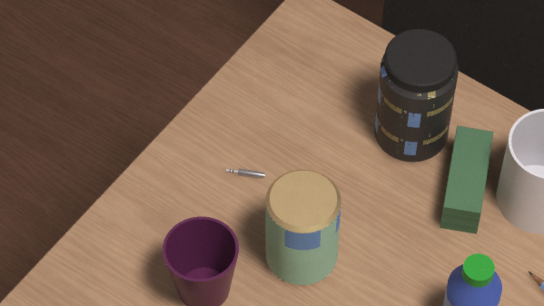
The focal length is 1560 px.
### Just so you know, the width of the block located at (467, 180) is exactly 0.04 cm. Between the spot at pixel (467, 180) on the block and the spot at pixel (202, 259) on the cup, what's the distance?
roughly 0.29 metres

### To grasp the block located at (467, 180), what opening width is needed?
0.04 cm can't be right. It looks like about 0.04 metres.

